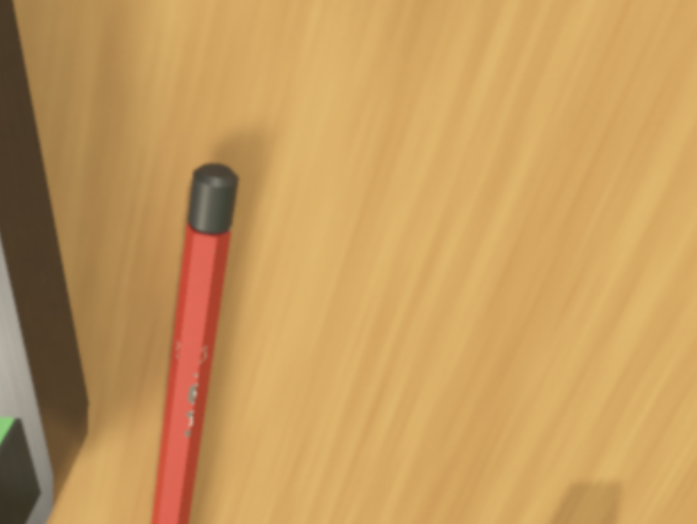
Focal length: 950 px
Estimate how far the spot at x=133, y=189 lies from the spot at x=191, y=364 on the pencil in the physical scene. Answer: About 3.1 centimeters.
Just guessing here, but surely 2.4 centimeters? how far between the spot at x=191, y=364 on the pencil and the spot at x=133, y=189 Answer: About 3.1 centimeters.
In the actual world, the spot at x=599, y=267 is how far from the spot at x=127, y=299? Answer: About 8 centimeters.
